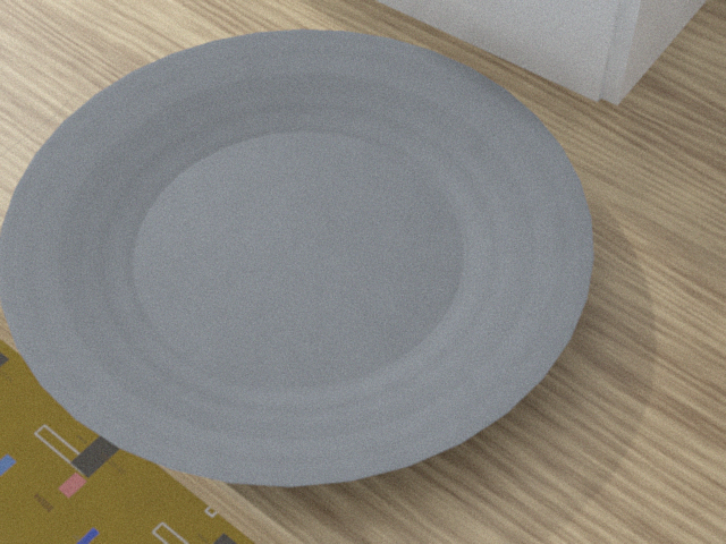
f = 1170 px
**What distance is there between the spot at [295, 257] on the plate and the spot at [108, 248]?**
It's about 7.9cm.

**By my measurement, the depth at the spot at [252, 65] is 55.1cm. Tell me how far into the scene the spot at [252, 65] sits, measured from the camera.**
Using the given value, 55.1cm.

